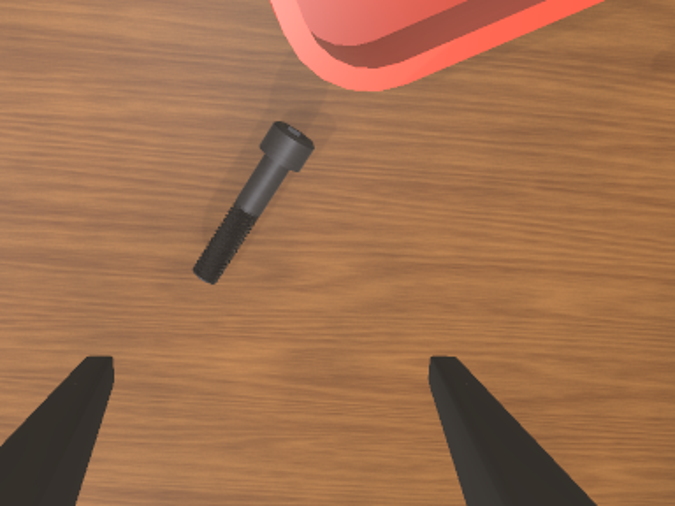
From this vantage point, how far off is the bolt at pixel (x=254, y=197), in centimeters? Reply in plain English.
Around 25.5 cm.
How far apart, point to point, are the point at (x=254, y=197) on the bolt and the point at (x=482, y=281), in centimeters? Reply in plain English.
The distance is about 9.1 cm.
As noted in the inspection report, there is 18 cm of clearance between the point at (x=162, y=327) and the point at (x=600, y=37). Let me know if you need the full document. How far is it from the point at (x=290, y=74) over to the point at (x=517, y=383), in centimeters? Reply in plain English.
It comes to 15 cm.
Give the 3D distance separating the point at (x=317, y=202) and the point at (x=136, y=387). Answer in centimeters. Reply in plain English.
I get 9.9 cm.
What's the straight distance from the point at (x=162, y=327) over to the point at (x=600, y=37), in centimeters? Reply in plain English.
That's given as 18 cm.
